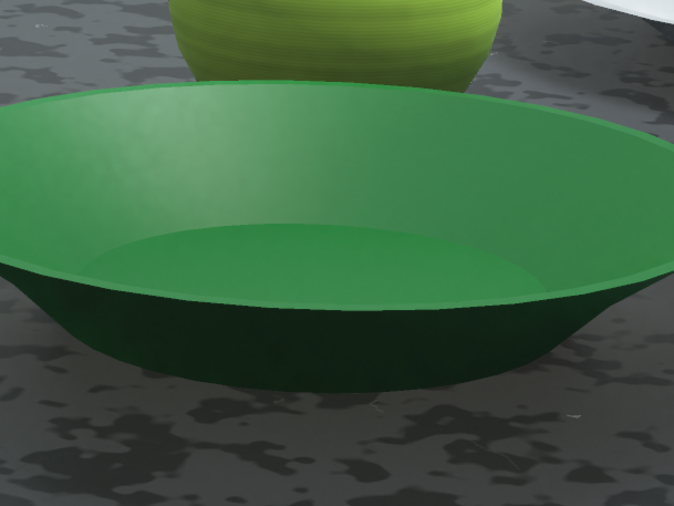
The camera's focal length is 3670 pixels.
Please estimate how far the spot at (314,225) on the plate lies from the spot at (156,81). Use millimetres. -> Roughly 124 mm.
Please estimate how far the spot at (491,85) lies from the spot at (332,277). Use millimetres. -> 160 mm or so.
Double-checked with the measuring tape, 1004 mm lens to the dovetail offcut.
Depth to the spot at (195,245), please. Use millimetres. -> Approximately 633 mm.
